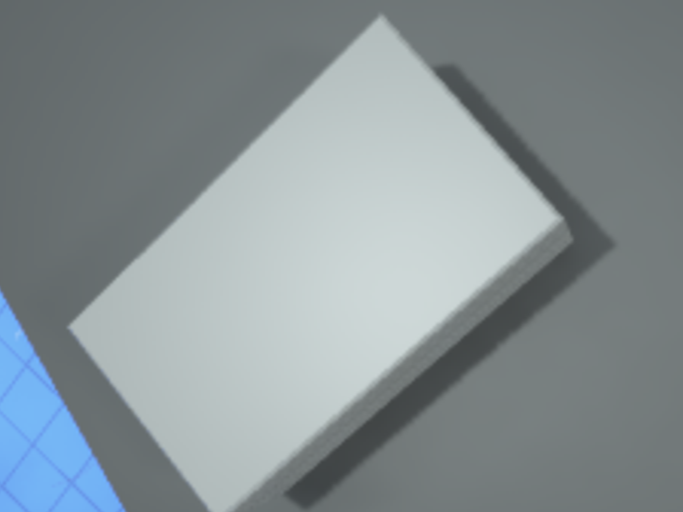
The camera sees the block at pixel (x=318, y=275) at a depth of 18.1cm.
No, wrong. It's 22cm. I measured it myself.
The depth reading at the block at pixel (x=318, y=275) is 22cm.
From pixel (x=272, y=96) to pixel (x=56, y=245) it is 8.8cm.
